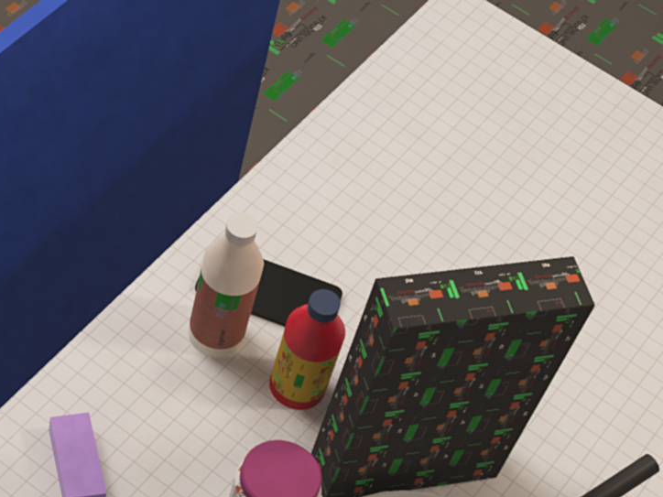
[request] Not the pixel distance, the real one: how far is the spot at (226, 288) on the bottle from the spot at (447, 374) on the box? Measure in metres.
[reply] roughly 0.25 metres
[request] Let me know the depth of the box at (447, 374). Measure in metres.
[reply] About 1.39 metres from the camera.
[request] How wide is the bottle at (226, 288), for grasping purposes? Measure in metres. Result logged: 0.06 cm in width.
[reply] That 0.06 cm doesn't fit this picture. I'd estimate 0.06 metres.
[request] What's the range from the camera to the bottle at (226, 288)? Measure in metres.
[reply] Its depth is about 1.54 metres.
